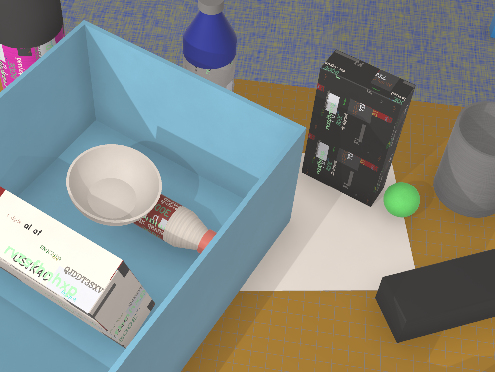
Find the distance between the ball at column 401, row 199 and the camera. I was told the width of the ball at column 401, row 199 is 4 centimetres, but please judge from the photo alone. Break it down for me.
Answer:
Physical size: about 4.2 cm
Edges: (383, 199), (419, 199)
Size in the image = 419 - 383 = 36 px
Focal length: about 820 px
Distance = focal length * physical size / size in the image = 820 * 4.2 / 36 = 95.7 cm
